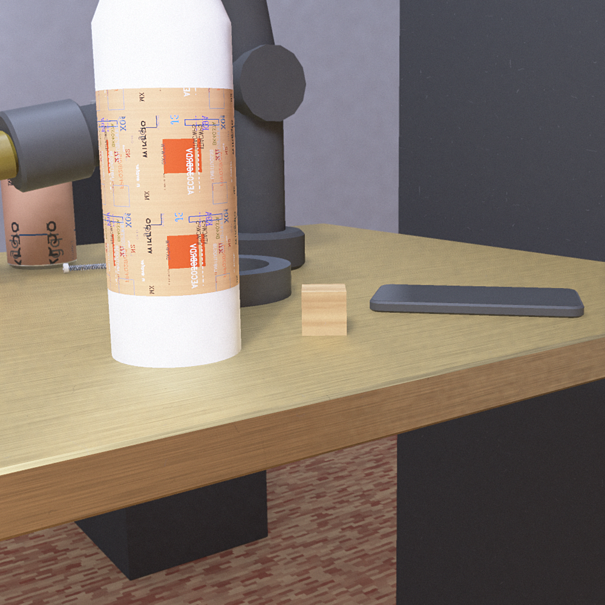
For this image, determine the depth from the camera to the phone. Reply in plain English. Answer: Roughly 23.7 inches.
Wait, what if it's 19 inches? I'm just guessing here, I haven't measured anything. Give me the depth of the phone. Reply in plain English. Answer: Close to 23.7 inches.
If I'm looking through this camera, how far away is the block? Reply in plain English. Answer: That's 21.2 inches.
